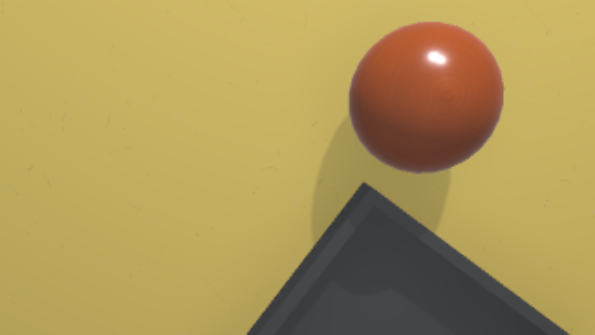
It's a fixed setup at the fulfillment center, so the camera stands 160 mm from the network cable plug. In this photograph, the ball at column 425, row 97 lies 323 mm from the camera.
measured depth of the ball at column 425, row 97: 323 mm.
